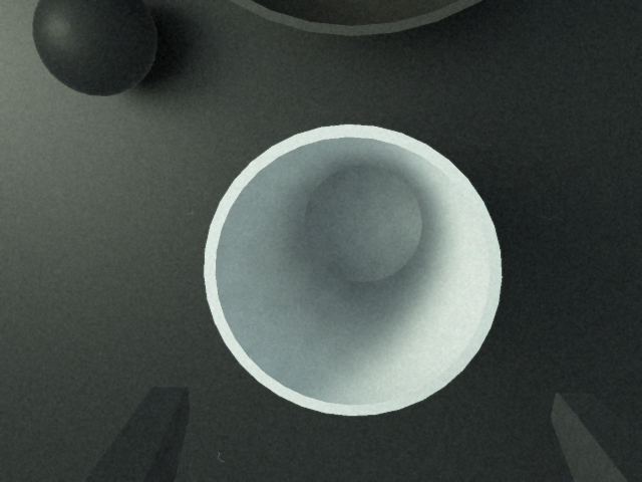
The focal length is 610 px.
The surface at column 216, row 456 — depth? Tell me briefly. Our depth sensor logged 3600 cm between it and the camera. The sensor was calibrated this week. I think there's been a mix-up: it looks like 27.3 cm, not 3600 cm.
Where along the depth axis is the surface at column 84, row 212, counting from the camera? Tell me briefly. 25.9 cm, roughly.
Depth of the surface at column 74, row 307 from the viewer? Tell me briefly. The camera is 26.7 cm from the surface at column 74, row 307.
